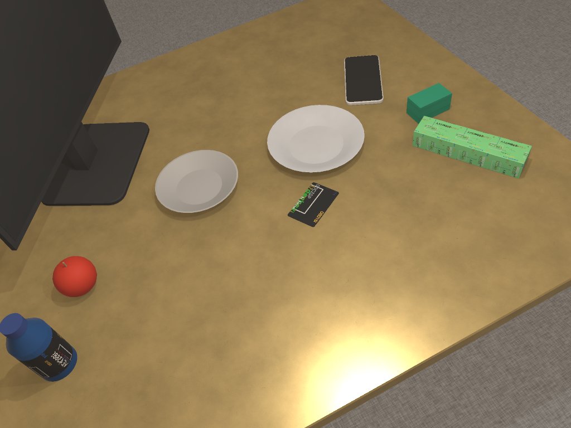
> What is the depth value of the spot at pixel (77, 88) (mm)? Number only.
922
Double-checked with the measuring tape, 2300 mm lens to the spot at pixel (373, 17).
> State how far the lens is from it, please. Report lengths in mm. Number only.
2300
